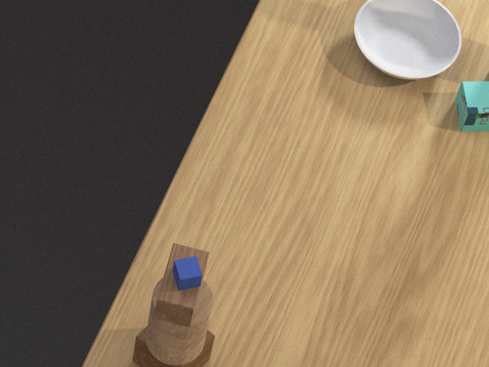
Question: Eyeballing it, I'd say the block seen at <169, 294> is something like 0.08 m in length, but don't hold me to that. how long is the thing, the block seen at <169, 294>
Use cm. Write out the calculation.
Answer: Depth: about 166.1 cm
Opposite edges: (171, 322), (191, 247)
Span in the image = sqrt((191 - 171)^2 + (322 - 247)^2) = 78 px
Focal length: about 1820 px
Physical span = depth * span in the image / focal length = 166.1 * 78 / 1820 = 7.1 cm
